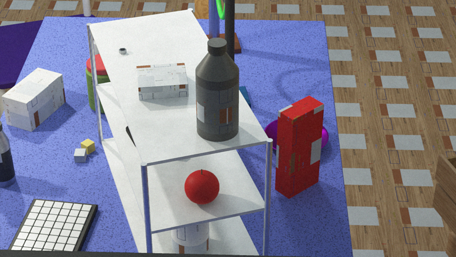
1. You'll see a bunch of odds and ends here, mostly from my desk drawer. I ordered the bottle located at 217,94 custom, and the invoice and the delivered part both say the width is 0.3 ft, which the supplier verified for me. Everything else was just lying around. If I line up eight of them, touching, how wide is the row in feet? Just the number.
2.4
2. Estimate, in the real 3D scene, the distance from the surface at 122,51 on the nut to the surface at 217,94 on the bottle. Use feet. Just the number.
1.5
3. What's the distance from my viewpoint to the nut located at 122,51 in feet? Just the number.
7.3
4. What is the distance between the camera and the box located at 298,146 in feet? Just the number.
7.5
